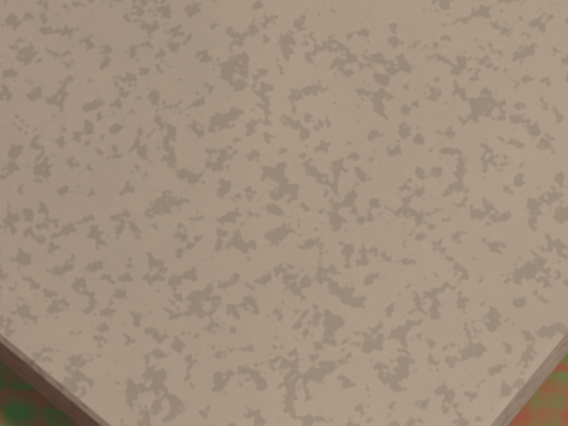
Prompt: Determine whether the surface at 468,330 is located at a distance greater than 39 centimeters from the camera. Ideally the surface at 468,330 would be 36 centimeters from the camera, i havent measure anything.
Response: No.

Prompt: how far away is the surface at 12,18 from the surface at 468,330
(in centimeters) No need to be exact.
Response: 8 centimeters.

